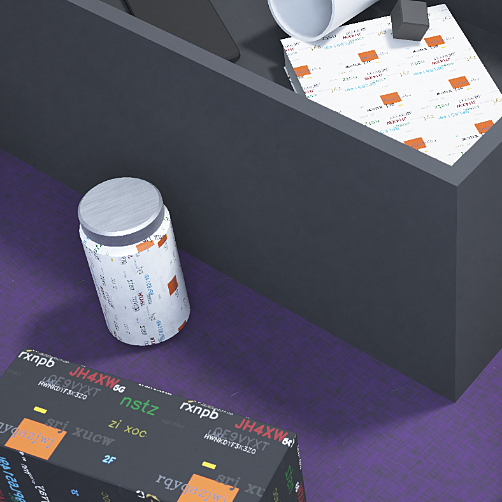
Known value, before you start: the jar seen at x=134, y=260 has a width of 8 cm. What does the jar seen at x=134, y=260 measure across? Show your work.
Actual span = 8.0 cm (from the question)
There's nothing to calculate: the width is 8.0 cm.
